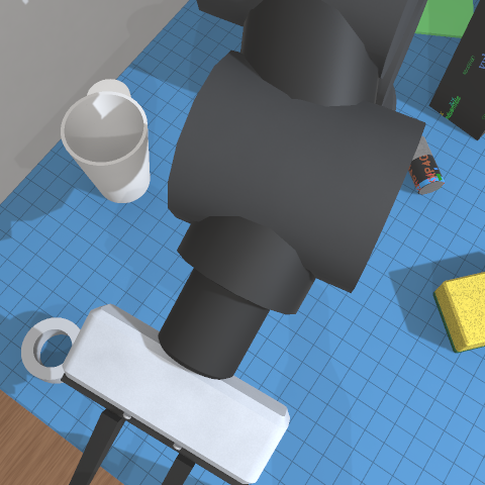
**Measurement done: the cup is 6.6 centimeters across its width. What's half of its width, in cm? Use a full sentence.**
That would be 3.3 centimeters.

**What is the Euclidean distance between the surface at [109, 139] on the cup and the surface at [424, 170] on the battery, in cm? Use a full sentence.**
The straight-line distance between the surface at [109, 139] on the cup and the surface at [424, 170] on the battery is 29 centimeters.

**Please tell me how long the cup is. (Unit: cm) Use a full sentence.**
Along its longest axis, the cup measures 9.6 centimeters.

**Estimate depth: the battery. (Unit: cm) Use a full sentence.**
The camera depth at the battery is 56.7 centimeters.

